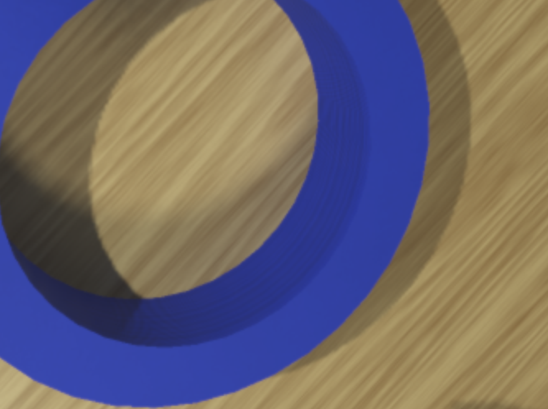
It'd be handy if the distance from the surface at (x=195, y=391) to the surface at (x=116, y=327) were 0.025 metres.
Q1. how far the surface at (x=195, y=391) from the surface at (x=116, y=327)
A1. About 0.022 metres apart.

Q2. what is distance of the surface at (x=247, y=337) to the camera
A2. Roughly 0.205 metres.

